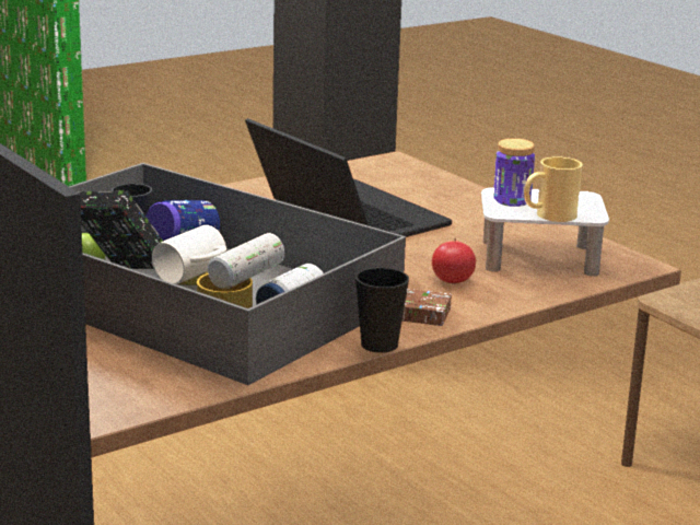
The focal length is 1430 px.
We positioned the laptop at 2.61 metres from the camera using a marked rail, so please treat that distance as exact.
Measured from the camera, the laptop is 2.61 metres away.
